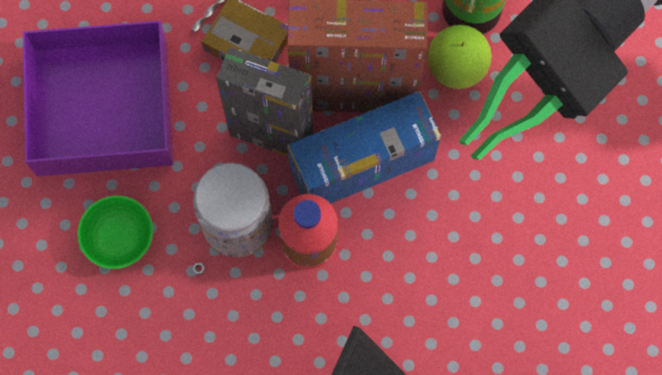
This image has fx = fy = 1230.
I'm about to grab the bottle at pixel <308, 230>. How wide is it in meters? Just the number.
0.06
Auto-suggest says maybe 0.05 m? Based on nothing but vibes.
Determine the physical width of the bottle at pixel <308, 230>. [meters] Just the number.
0.06
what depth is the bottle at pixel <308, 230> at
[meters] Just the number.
1.36
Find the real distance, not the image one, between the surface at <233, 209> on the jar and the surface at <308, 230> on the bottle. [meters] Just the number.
0.09
